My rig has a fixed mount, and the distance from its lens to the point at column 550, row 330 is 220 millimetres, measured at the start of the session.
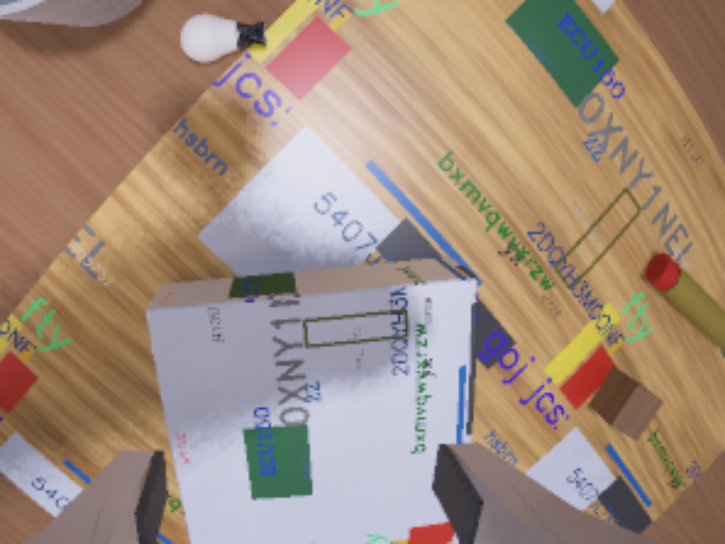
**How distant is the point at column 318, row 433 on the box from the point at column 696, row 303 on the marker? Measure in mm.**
172

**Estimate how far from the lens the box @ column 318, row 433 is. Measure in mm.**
179

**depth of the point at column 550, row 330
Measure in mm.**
220

